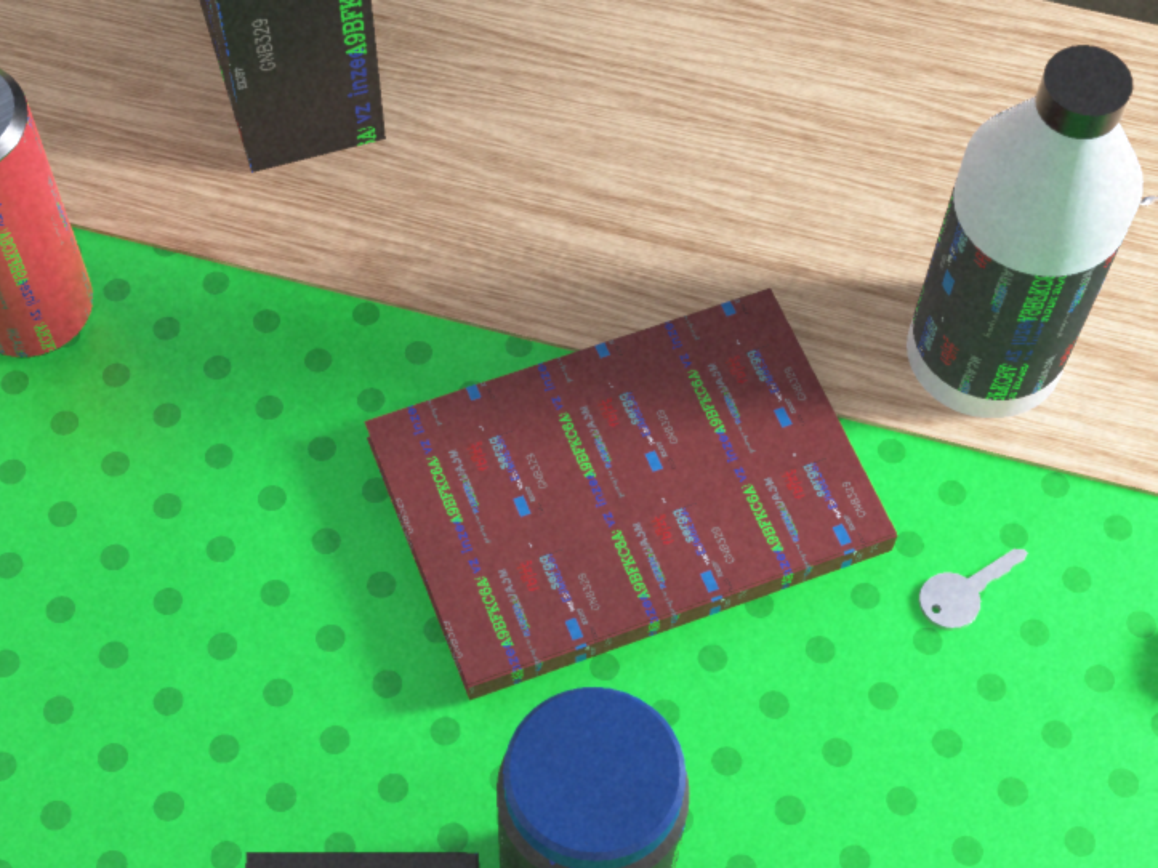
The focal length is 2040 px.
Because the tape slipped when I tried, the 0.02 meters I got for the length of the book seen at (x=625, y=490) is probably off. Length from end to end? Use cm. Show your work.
Depth ≈ 79.9 cm
Opposite edges: (415, 561), (833, 413)
Size in pixels = √((833 − 415)² + (561 − 413)²) = 443 px
Actual size = depth × size in pixels / focal length = 79.9 × 443 / 2040 = 17.4 cm
